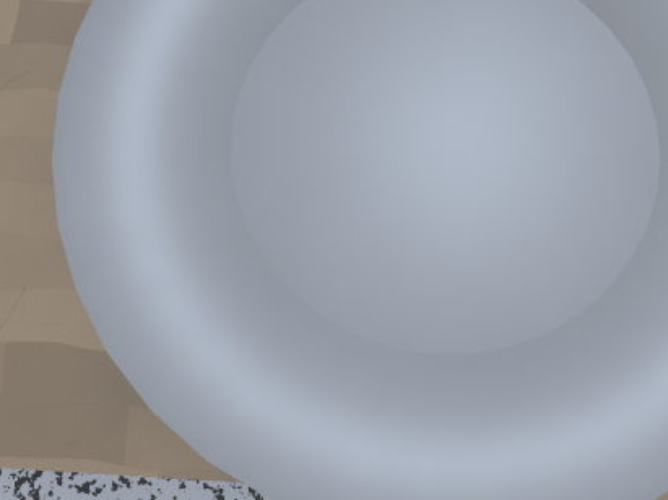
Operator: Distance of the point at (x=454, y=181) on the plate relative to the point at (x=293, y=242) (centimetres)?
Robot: 4.2 cm
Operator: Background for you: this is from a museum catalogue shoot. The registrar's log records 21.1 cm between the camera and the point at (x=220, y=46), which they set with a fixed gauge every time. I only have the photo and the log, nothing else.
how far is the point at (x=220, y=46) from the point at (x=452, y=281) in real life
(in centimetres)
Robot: 8.6 cm
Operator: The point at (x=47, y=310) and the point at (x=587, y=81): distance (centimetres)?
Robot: 15 cm
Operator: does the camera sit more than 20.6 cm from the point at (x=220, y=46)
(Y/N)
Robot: Y
